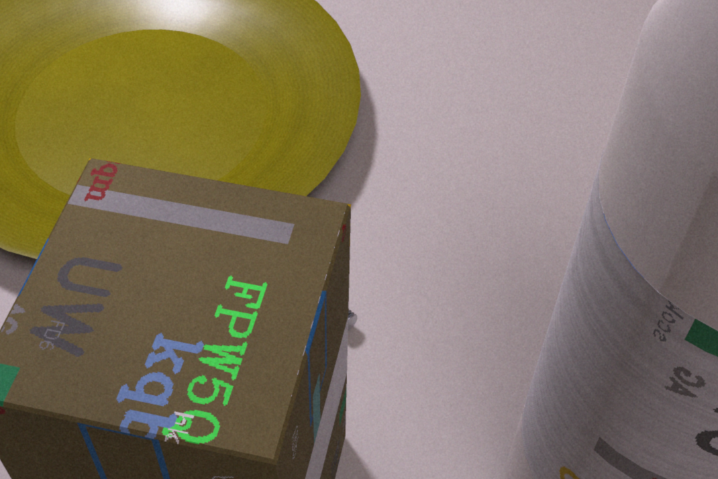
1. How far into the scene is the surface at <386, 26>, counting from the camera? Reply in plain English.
Relative to the camera, the surface at <386, 26> sits at a depth of 47.5 cm.
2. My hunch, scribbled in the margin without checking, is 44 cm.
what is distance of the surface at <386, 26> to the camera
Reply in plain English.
Relative to the camera, the surface at <386, 26> sits at a depth of 47.5 cm.
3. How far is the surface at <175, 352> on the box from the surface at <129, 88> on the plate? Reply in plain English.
Measured point to point, the surface at <175, 352> on the box and the surface at <129, 88> on the plate are 24.9 cm apart.
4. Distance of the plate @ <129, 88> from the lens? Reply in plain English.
The plate @ <129, 88> is at a depth of 43.9 cm.
